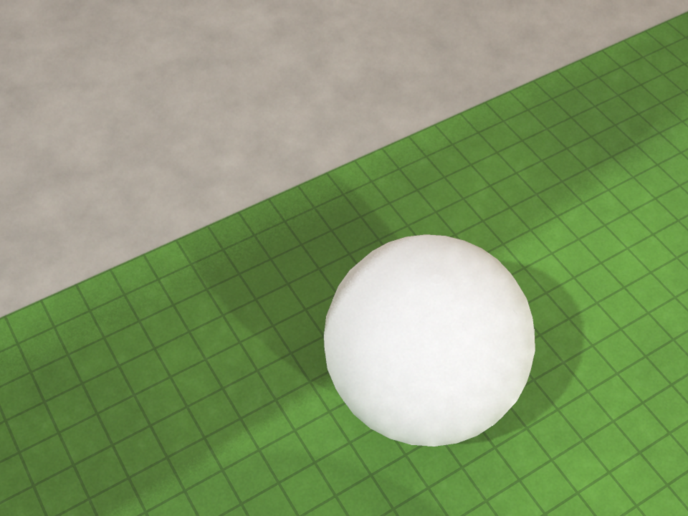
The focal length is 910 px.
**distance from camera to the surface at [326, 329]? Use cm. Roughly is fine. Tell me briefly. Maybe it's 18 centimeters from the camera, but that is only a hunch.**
Somewhere near 20 centimeters.

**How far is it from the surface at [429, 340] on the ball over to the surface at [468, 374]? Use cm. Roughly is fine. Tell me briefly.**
Somewhere around 1 centimeter.

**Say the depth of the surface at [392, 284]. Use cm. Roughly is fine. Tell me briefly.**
About 19 centimeters from the camera.

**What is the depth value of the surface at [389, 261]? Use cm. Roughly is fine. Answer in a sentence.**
That's 20 centimeters.

